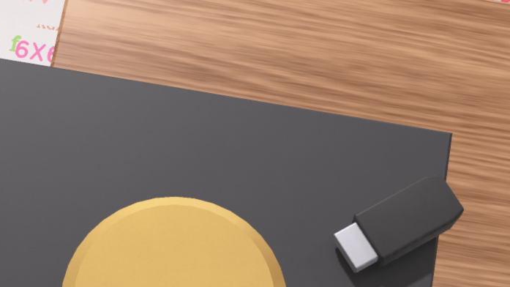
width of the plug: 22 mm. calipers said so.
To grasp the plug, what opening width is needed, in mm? 22
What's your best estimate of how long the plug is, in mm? 49
